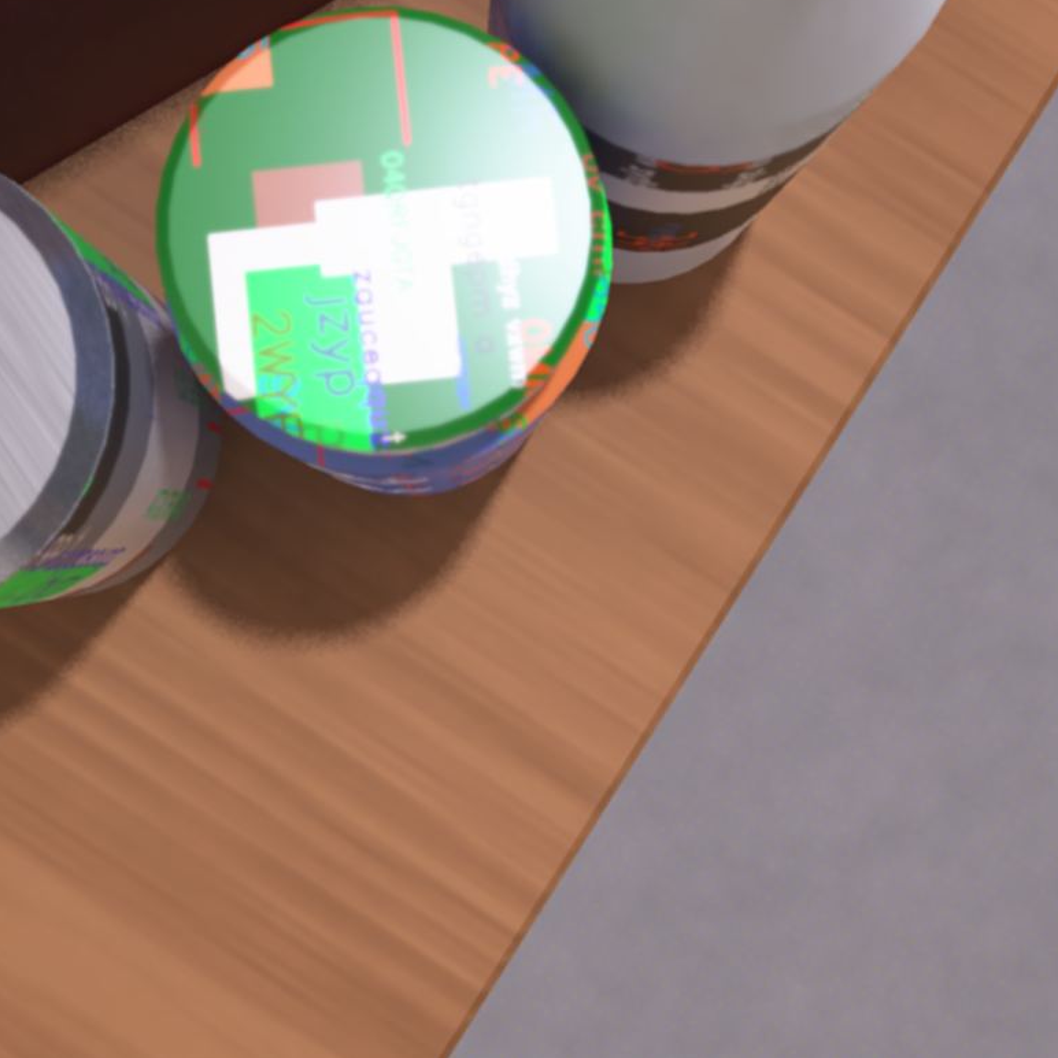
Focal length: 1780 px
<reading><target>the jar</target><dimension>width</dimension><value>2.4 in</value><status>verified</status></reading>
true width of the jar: 2.4 in.
